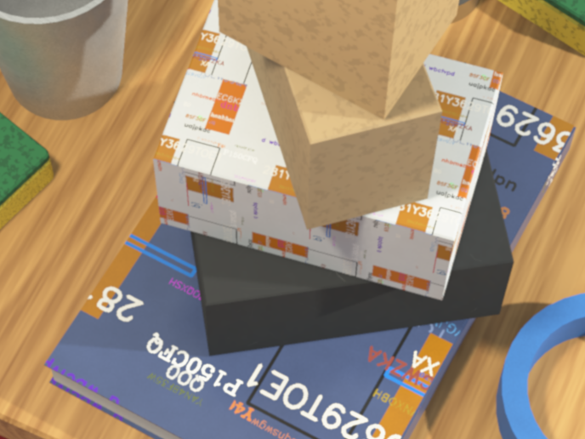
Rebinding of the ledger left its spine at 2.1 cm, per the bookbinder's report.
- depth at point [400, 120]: 65.9 cm.
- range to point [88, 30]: 81.8 cm.
